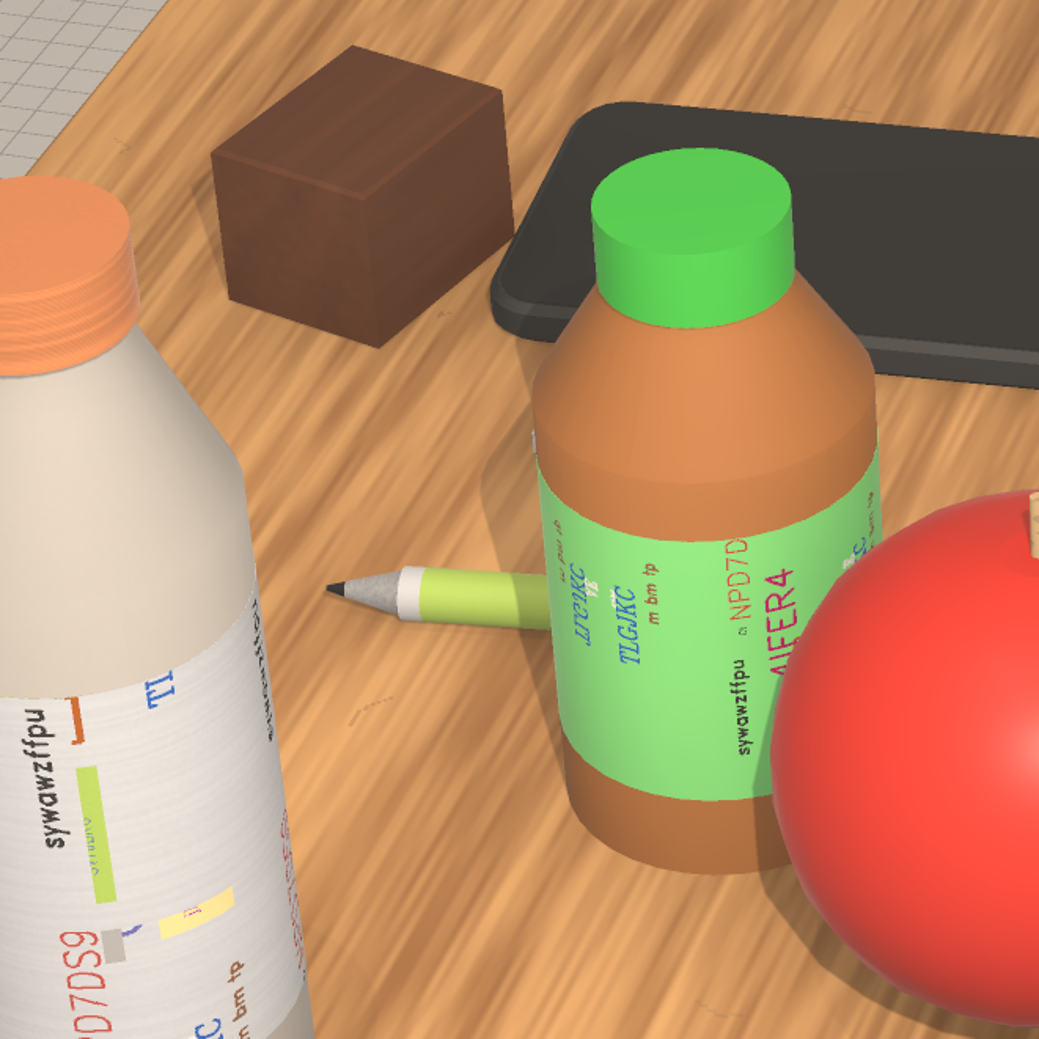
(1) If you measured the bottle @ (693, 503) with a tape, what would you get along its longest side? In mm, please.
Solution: 116 millimetres
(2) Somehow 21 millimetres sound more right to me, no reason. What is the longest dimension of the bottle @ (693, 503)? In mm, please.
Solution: 116 millimetres
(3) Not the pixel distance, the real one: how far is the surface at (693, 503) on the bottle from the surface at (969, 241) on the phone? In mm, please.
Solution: 186 millimetres
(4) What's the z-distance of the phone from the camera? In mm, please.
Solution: 982 millimetres
